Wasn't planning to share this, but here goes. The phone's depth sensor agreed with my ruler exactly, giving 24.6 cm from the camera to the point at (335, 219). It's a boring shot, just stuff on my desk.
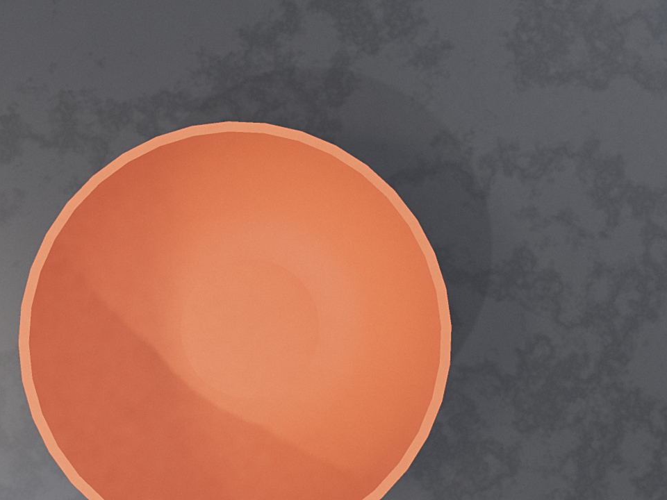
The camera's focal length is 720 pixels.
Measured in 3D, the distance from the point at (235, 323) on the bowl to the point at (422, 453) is 8.2 cm.
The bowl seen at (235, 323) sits 25.7 cm from the camera.
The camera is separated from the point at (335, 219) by 24.6 cm.
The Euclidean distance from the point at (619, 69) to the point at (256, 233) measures 14.8 cm.
